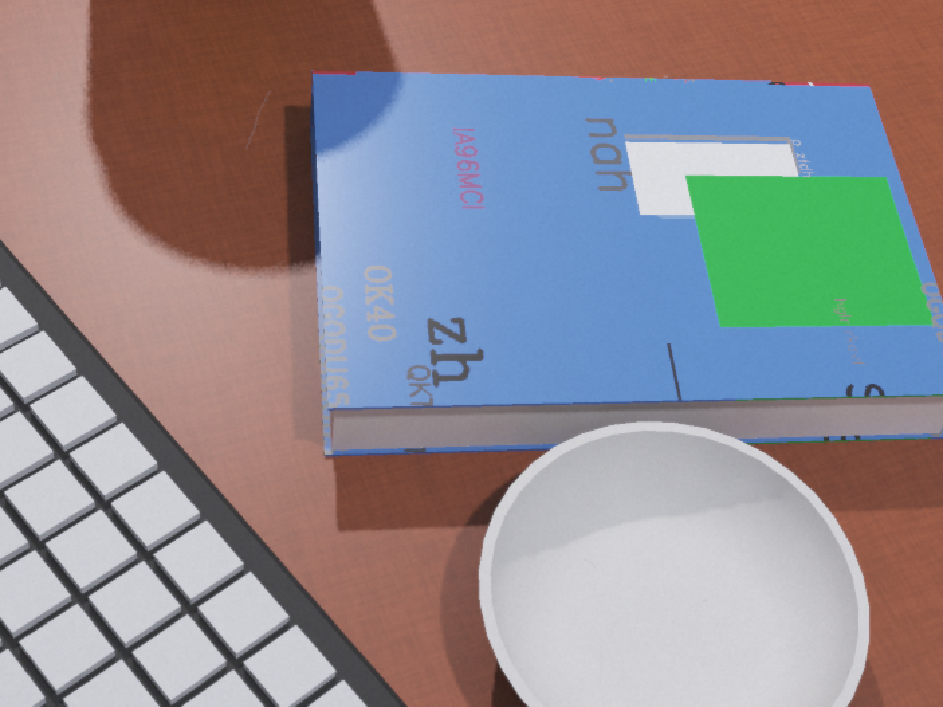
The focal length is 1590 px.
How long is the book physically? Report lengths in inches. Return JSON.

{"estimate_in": 7.5}

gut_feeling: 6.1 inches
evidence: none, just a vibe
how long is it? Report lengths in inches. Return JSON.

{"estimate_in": 7.5}

